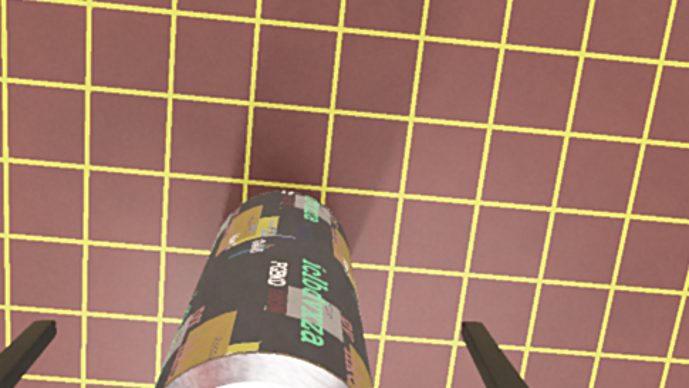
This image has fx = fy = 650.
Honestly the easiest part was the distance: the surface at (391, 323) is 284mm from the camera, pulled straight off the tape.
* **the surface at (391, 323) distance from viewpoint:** 284mm
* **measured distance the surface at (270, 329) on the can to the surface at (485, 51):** 156mm
